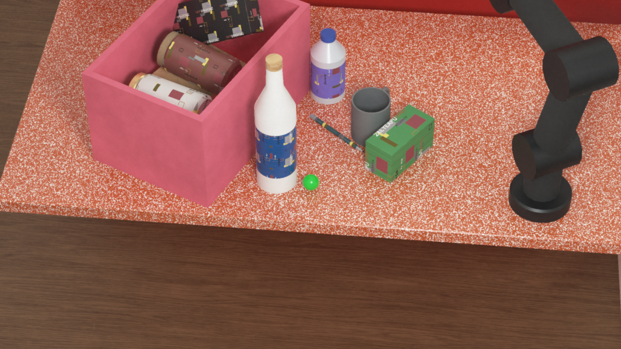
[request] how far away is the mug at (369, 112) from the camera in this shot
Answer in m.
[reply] 2.98 m.
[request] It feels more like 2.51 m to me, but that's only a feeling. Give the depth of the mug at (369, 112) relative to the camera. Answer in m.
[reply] 2.98 m.
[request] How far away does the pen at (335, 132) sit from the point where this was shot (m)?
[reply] 3.06 m.
